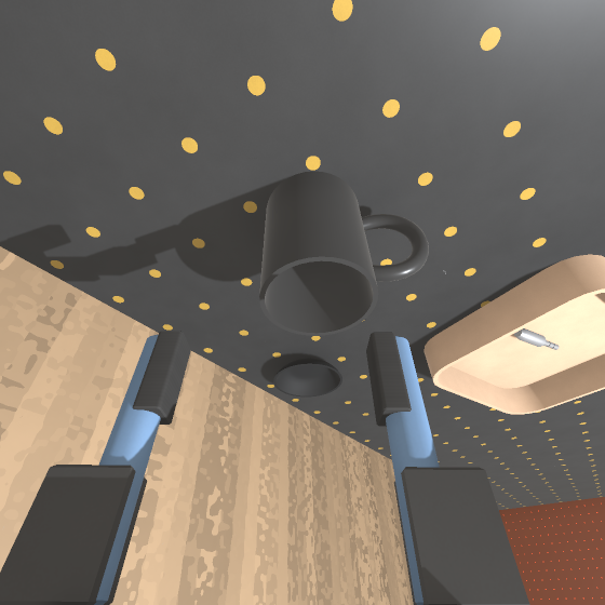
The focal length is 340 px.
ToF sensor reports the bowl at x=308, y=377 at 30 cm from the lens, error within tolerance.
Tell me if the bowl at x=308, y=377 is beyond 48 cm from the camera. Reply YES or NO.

NO

